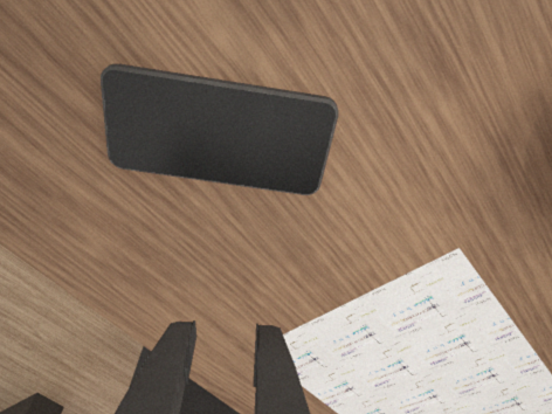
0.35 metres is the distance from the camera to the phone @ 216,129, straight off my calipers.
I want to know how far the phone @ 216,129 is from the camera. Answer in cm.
35

